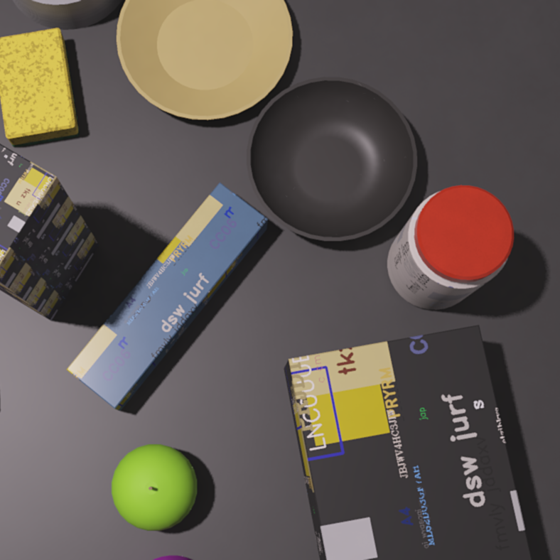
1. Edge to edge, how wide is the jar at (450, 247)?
7.1 cm
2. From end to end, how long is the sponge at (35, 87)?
9.1 cm
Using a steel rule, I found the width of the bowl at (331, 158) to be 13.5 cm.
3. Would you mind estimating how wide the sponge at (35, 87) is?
5.8 cm
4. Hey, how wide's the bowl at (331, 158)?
13.5 cm
